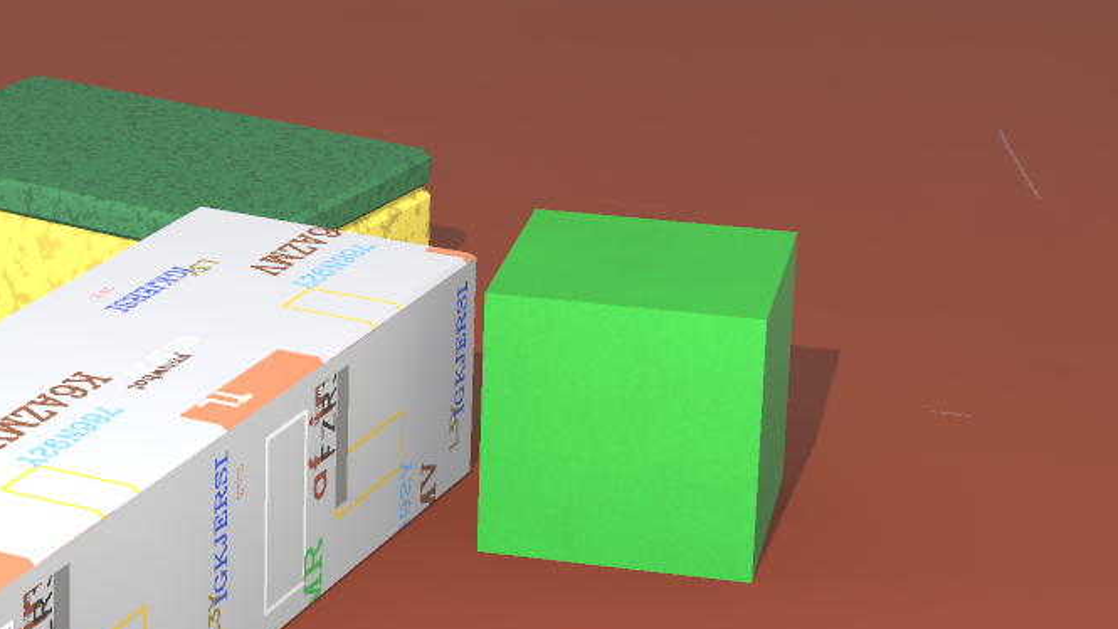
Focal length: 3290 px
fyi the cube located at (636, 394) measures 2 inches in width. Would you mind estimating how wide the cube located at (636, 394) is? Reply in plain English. Edge to edge, the cube located at (636, 394) spans 2 inches.
